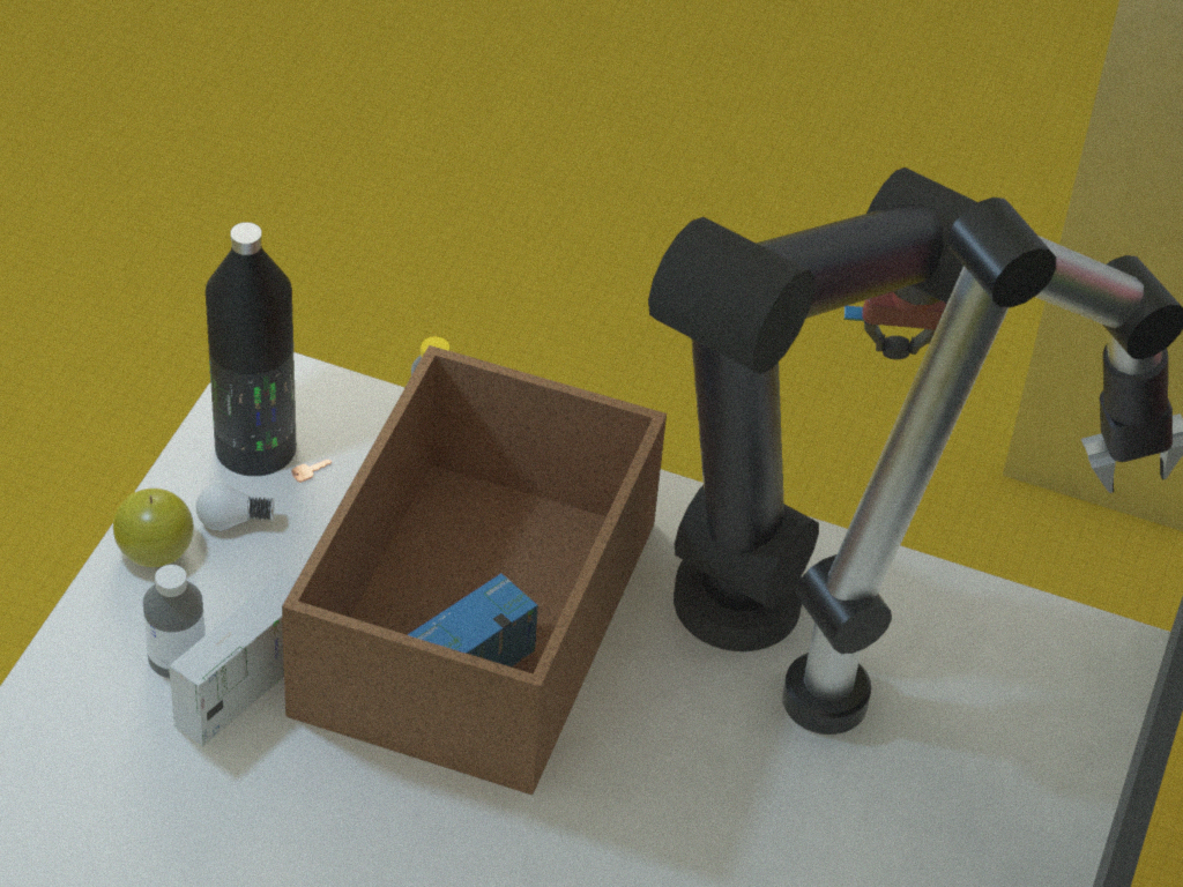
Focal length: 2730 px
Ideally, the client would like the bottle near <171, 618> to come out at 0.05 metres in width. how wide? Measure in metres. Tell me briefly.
I'd put it at 0.06 metres.

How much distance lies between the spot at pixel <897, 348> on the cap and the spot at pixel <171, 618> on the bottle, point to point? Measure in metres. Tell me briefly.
They're about 0.81 metres apart.

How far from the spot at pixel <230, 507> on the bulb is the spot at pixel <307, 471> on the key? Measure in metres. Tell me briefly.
About 0.12 metres apart.

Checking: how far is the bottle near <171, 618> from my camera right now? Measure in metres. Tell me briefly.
Somewhere near 2.66 metres.

